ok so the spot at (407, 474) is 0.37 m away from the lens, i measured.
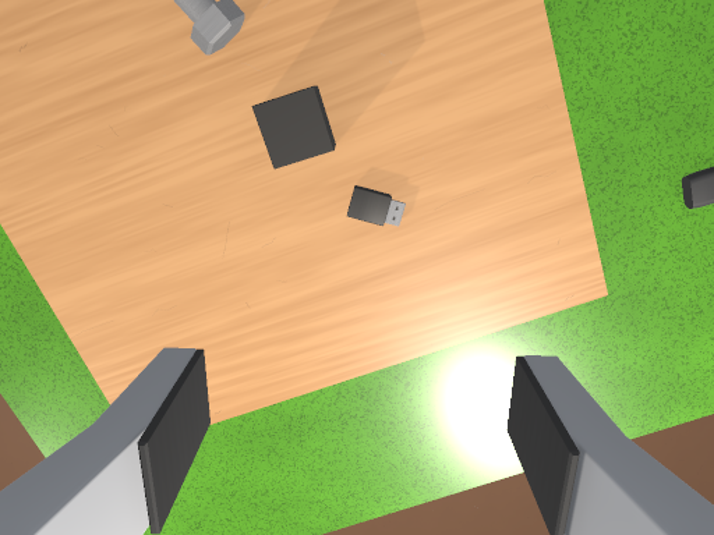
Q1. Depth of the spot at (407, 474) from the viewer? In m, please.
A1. 0.37

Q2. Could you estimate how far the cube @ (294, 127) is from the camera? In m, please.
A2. 0.259

